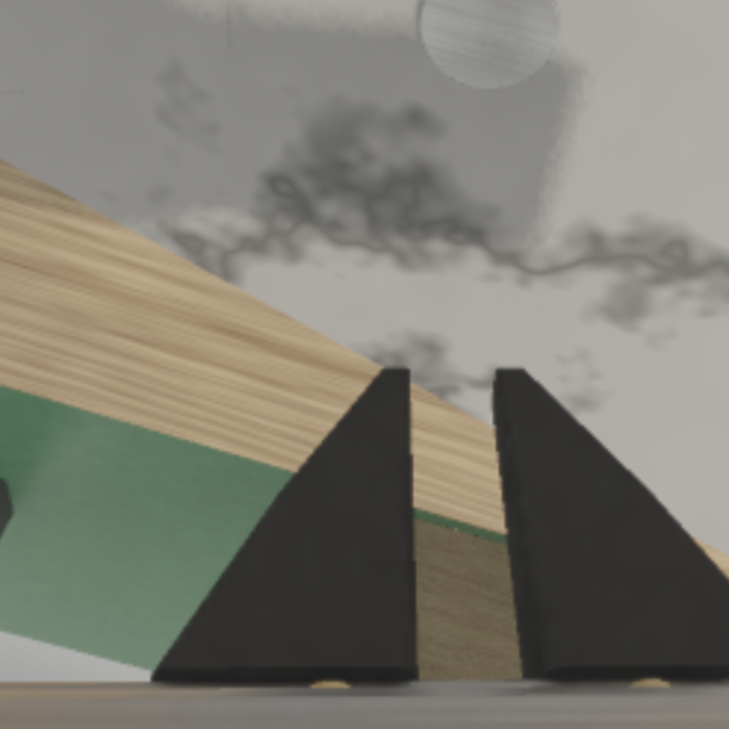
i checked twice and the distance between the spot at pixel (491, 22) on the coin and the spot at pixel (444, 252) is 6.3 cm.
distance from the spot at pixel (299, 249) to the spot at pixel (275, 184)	2.1 cm.
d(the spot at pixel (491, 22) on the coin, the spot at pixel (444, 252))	6.3 cm.
